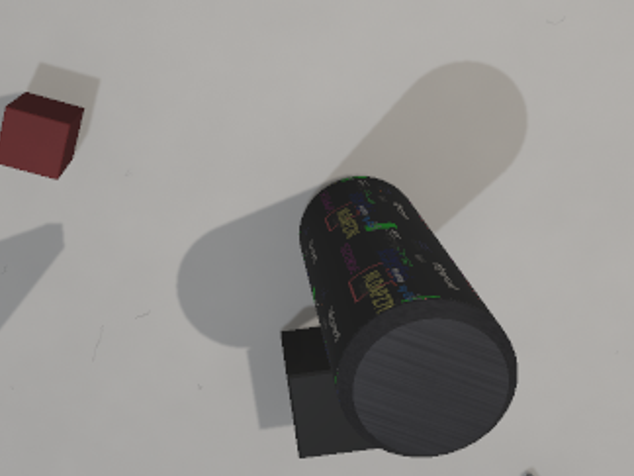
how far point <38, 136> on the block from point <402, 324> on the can 16.2 cm.
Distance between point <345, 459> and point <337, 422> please 6.6 cm.
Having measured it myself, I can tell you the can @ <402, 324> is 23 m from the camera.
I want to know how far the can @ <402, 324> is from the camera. 23 m can't be right. It looks like about 22.6 cm.
